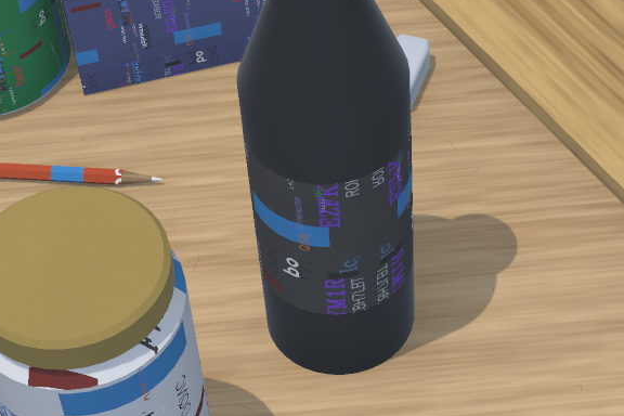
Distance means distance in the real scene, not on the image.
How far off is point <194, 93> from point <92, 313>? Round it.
26 centimeters
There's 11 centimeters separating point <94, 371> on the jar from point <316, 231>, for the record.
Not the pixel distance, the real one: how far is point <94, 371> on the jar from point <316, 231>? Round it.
11 centimeters
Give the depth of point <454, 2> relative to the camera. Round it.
83 centimeters
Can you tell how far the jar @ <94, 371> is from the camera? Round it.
57 centimeters
